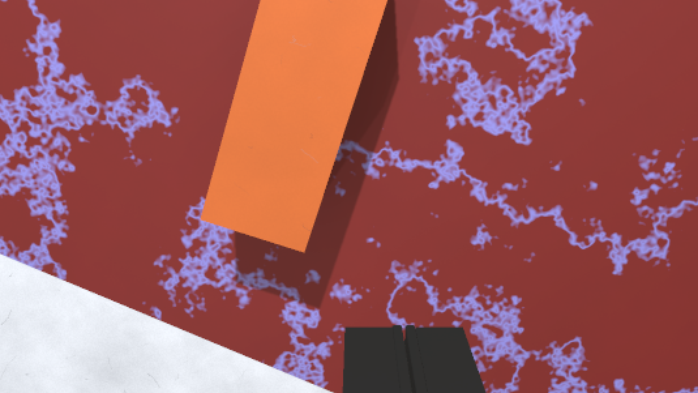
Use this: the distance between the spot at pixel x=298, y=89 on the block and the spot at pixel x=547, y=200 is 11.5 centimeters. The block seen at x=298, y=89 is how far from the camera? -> Approx. 17.3 centimeters
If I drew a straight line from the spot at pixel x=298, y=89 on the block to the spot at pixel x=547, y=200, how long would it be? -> 11.5 centimeters
